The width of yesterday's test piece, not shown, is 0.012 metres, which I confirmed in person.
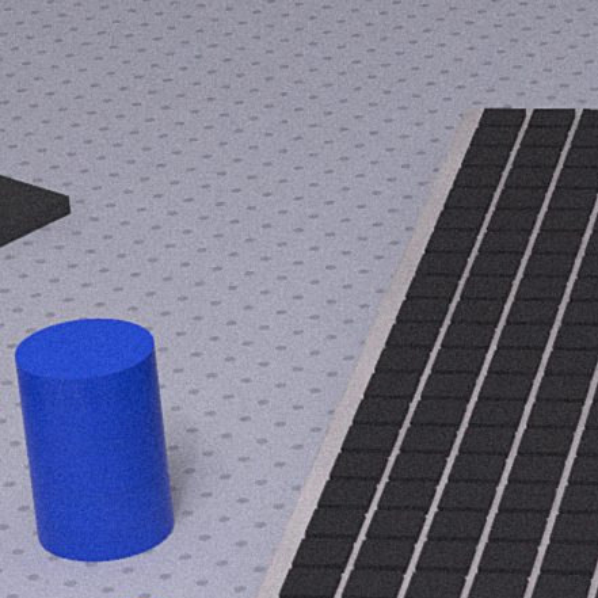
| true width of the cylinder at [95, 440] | 0.04 metres. |
